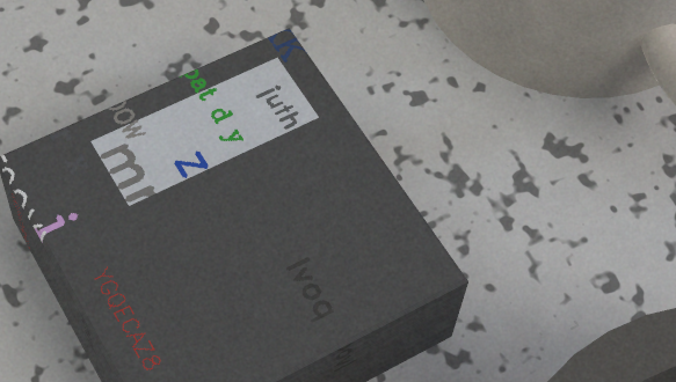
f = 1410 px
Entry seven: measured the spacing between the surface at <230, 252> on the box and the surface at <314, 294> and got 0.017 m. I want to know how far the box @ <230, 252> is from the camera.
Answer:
~0.249 m.
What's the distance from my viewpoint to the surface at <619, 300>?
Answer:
~0.277 m.
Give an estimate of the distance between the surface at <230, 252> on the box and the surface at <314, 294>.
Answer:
0.017 m.
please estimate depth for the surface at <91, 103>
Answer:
~0.293 m.
